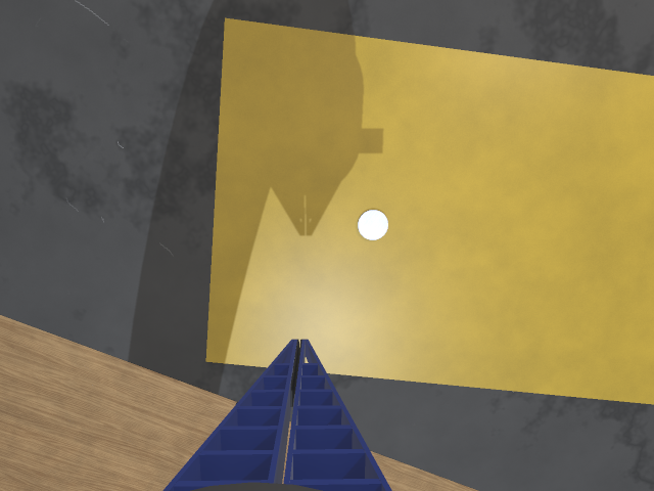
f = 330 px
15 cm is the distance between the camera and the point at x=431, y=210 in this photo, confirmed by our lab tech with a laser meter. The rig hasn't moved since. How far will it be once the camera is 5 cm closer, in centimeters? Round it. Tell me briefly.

That would be 10 cm.

